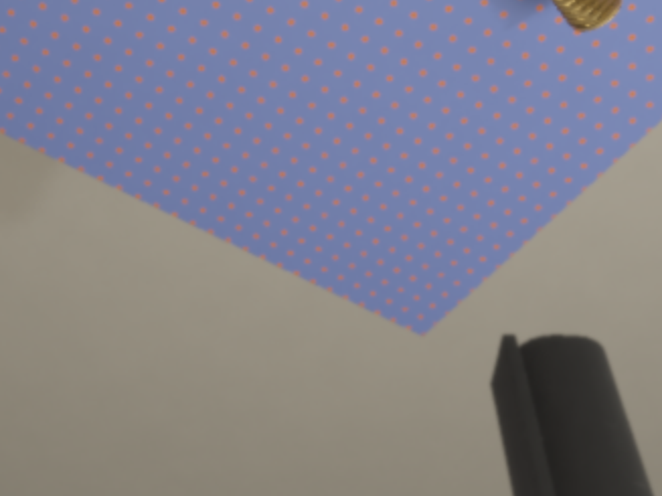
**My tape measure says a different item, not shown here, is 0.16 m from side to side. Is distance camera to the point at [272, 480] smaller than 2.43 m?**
Yes.

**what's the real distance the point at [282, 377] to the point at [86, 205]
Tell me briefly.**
They're about 0.51 m apart.

